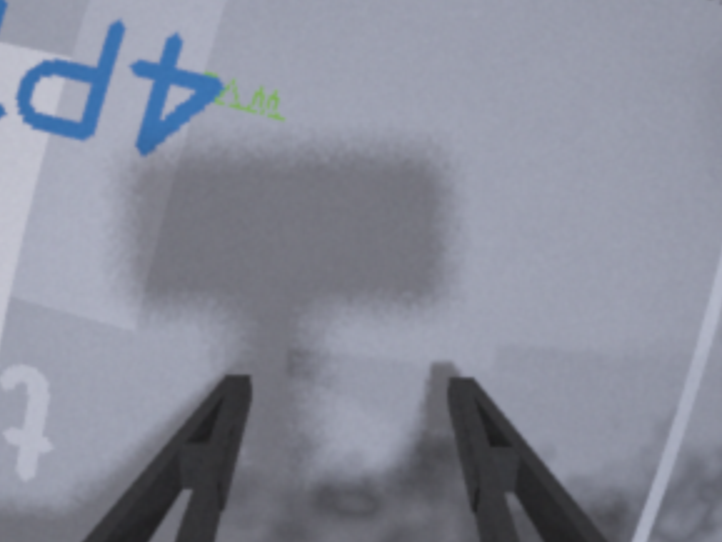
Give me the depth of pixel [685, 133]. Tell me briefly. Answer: Around 0.14 m.
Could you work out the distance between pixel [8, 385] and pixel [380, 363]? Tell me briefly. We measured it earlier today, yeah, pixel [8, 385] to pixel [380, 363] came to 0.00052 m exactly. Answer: It looks closer to 0.067 m, so I'd double-check that 0.00052 m.
